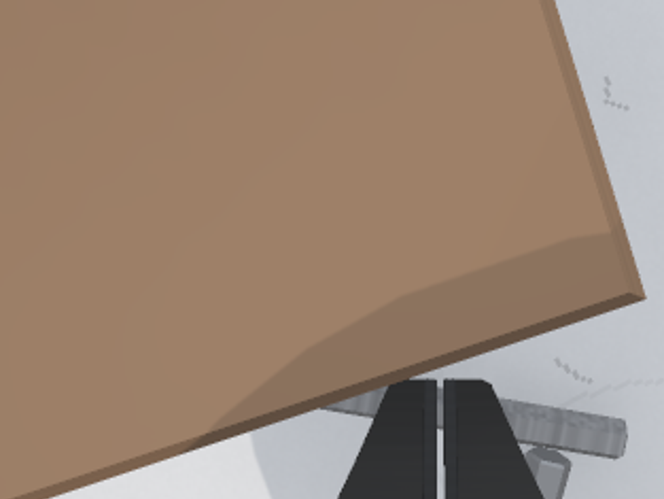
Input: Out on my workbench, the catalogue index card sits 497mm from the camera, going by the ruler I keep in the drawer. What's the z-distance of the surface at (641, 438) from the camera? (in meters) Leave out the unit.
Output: 0.134
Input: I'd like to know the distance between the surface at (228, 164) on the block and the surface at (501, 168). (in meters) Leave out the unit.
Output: 0.02
